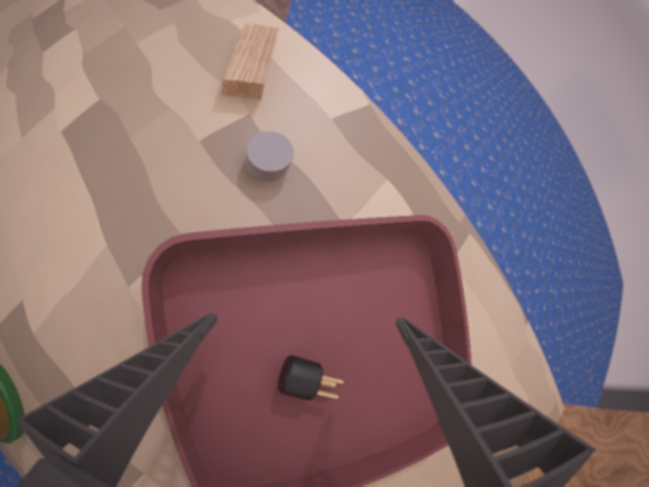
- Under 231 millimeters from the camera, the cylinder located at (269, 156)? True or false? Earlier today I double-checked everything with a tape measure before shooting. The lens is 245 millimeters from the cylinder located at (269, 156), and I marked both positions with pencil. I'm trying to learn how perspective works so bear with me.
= false
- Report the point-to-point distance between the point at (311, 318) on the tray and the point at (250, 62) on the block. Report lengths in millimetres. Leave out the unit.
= 286
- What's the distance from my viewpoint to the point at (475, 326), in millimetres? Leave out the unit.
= 310
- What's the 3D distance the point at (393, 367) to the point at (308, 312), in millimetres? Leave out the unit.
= 111
